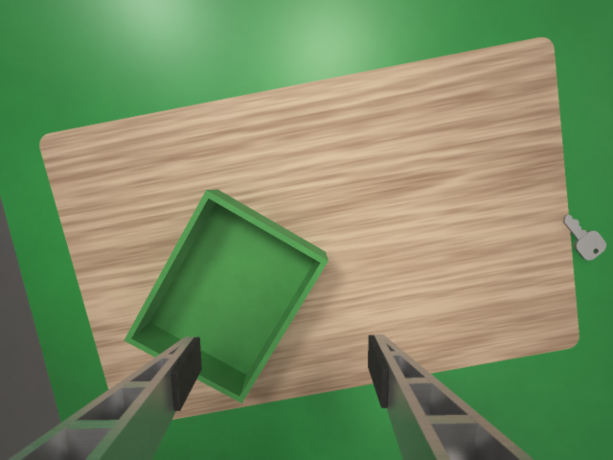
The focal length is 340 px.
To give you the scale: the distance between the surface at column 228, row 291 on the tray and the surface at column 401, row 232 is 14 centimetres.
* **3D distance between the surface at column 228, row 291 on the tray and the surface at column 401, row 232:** 14 centimetres
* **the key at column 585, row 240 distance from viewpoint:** 25.9 centimetres
